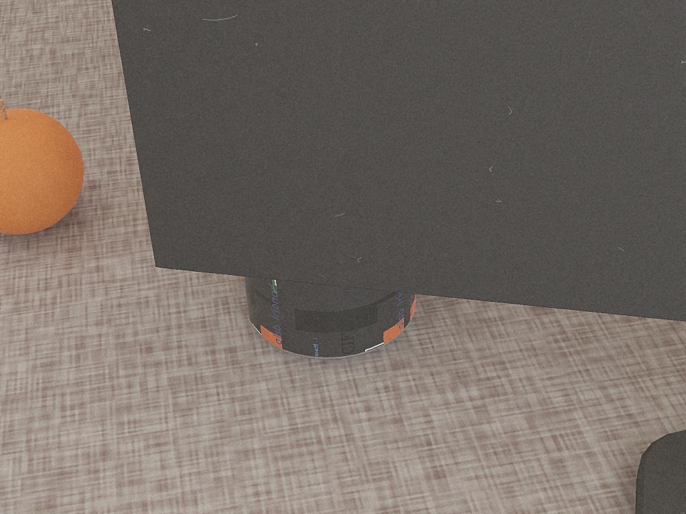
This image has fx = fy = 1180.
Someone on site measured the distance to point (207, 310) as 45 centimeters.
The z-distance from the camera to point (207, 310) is 45 centimeters.
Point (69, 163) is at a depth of 47.9 centimeters.
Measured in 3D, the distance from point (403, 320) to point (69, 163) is 15.5 centimeters.
